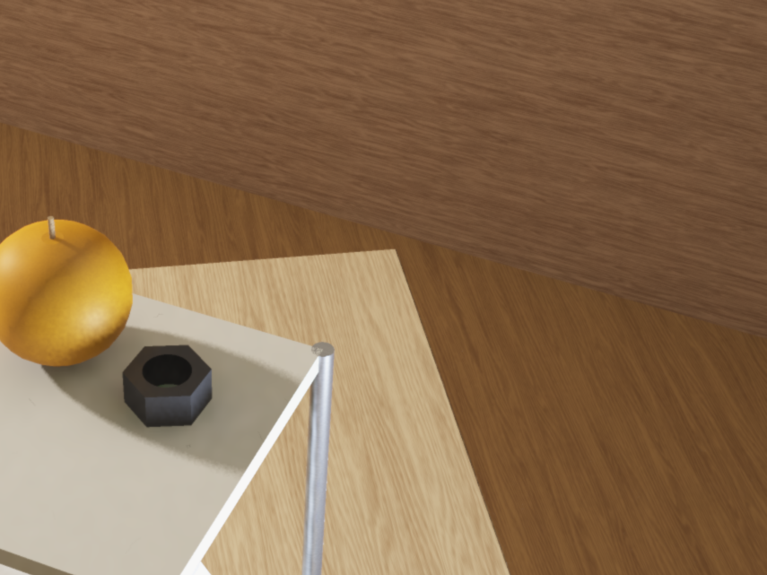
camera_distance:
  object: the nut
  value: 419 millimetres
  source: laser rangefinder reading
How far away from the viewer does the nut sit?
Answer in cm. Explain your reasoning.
Distance from the camera = 41.9 cm (your figure)
There's nothing to calculate: the depth is 41.9 cm.
